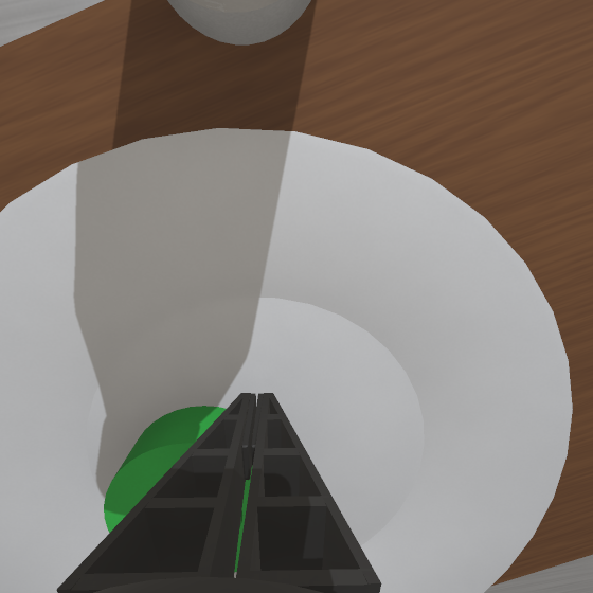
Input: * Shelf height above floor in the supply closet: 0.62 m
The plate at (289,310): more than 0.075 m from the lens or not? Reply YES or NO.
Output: YES
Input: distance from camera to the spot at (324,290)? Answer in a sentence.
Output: The camera is 0.102 m from the spot at (324,290).
